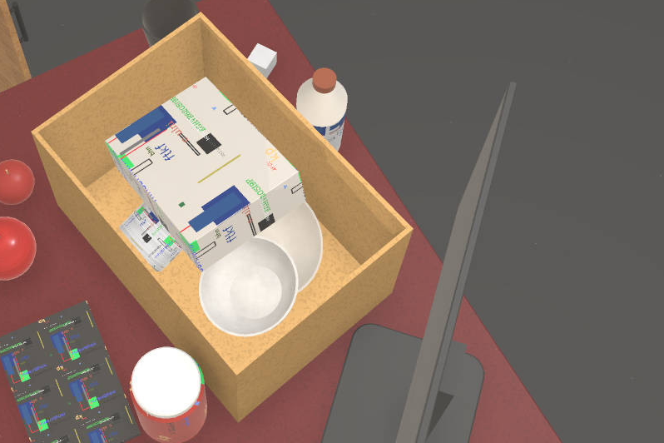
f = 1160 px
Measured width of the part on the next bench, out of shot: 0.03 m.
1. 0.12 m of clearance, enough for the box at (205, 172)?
no
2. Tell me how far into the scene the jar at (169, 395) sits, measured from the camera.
around 1.31 m
